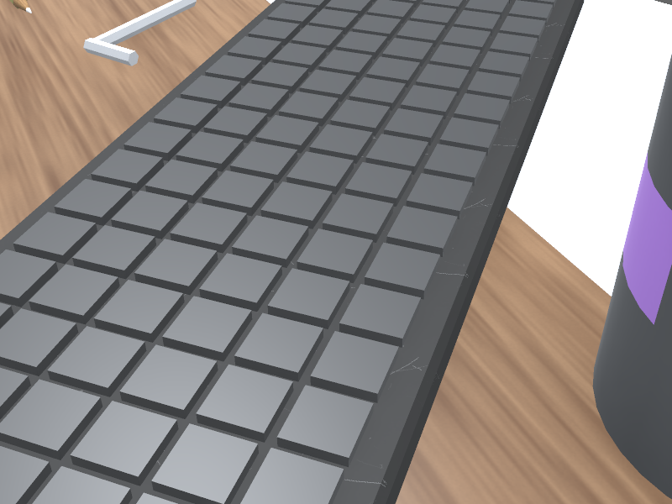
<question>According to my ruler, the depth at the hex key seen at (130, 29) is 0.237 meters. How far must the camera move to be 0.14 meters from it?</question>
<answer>0.097 meters</answer>
